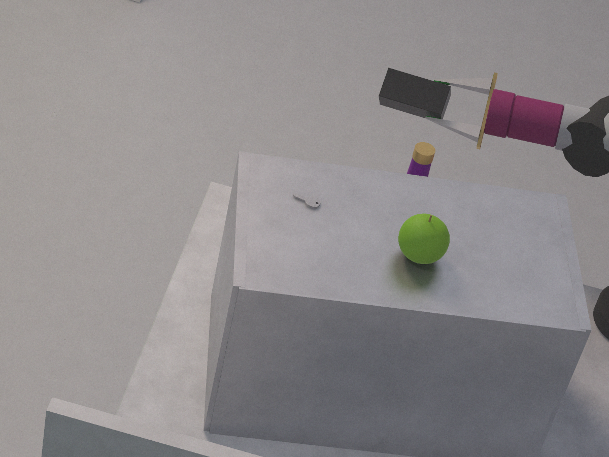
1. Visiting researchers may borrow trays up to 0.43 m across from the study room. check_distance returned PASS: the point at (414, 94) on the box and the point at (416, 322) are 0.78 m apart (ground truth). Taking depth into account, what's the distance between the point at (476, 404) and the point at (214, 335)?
Roughly 0.5 m
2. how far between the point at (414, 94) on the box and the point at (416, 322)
0.78 m
